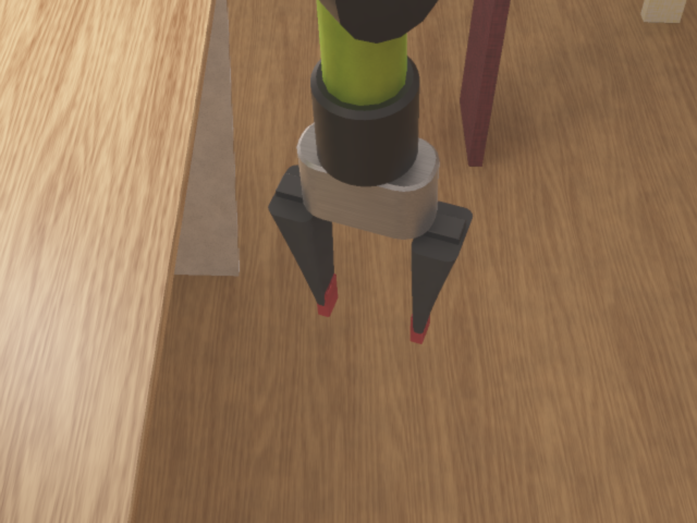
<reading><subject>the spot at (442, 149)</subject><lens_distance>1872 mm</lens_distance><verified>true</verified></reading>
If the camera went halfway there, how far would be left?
936 mm.
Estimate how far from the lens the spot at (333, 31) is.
372 mm.
